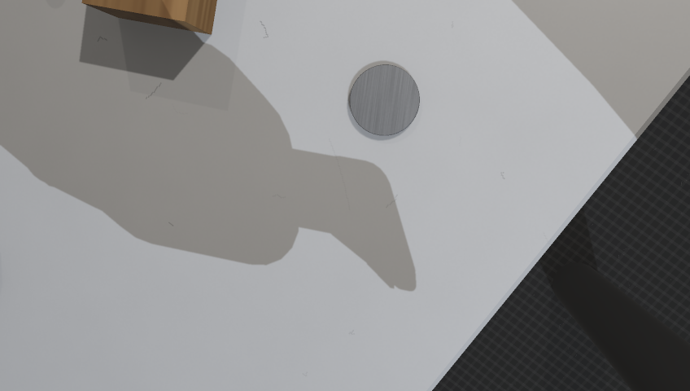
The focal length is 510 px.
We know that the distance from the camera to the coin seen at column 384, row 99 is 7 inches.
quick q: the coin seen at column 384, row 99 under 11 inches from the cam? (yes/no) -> yes
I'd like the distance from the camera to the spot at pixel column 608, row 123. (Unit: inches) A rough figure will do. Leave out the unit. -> 7
